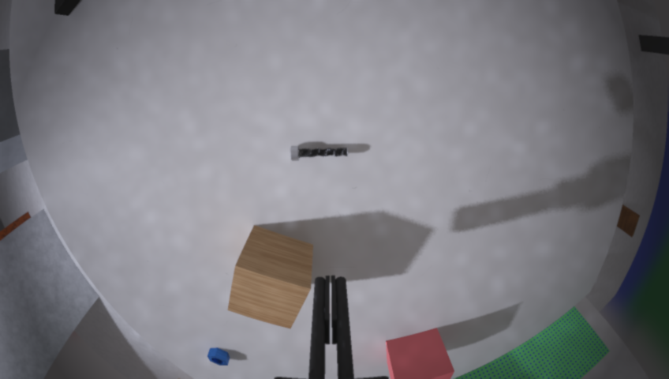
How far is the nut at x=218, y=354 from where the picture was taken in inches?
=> 9
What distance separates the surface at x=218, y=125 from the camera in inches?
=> 5
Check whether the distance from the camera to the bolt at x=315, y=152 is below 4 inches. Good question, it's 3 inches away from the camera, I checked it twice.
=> Yep.
